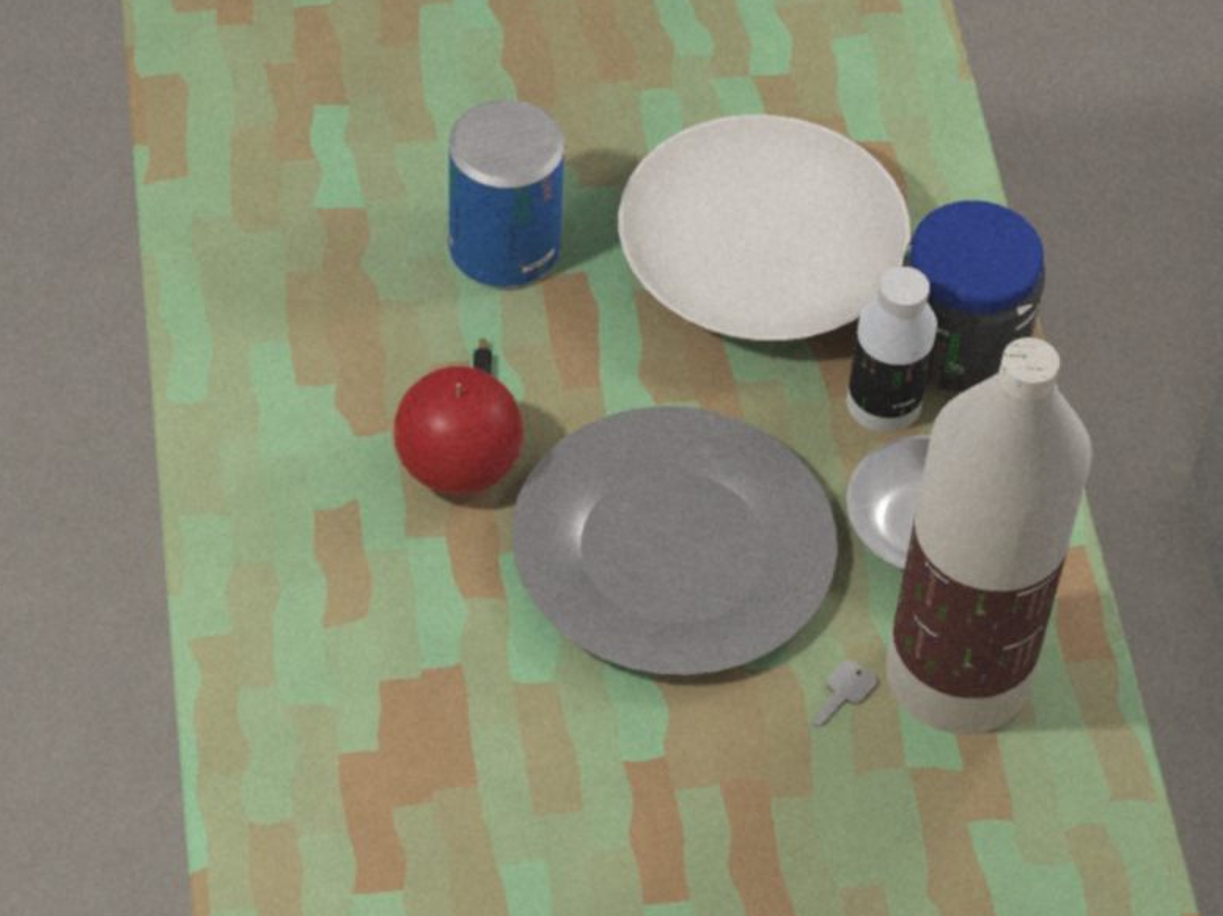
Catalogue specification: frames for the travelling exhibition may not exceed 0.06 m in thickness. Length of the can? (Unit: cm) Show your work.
Depth: about 219.0 cm
Endpoints: (506, 99), (506, 286)
Apparent size = 286 - 99 = 187 px
Focal length: about 3390 px
Actual size = depth * apparent size / focal length = 219.0 * 187 / 3390 = 12.1 cm
